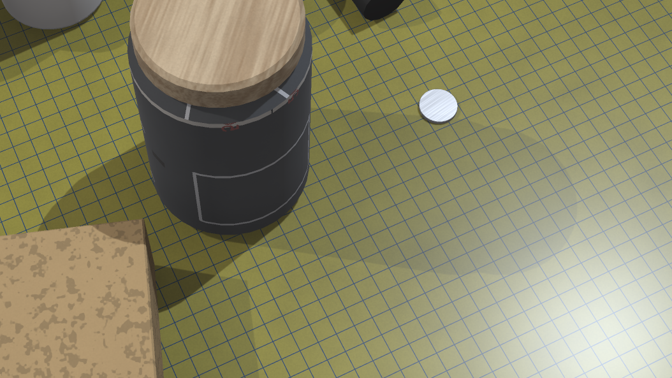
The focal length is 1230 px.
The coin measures 18 mm across.
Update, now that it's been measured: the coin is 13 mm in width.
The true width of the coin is 13 mm.
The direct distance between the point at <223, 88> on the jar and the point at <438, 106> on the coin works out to 119 mm.
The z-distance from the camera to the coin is 419 mm.
